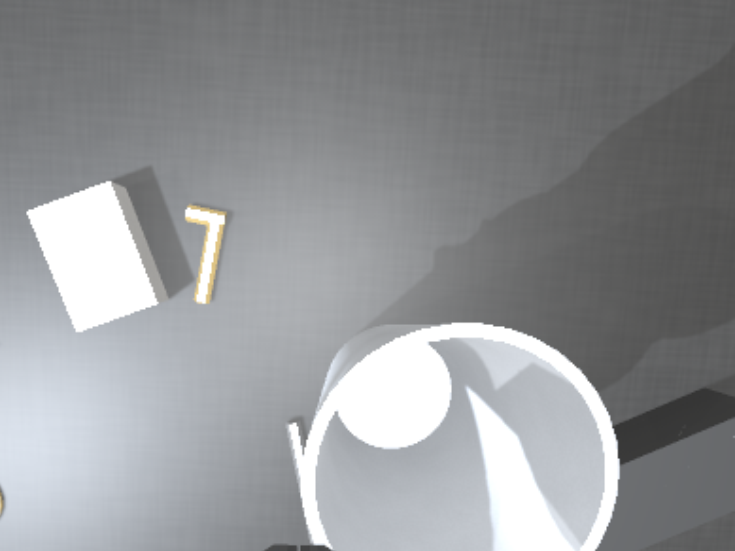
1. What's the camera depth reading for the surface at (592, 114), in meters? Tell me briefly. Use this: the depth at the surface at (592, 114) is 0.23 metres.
It's 0.23 metres away.
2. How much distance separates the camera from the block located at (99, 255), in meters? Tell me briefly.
The camera is 0.19 metres from the block located at (99, 255).
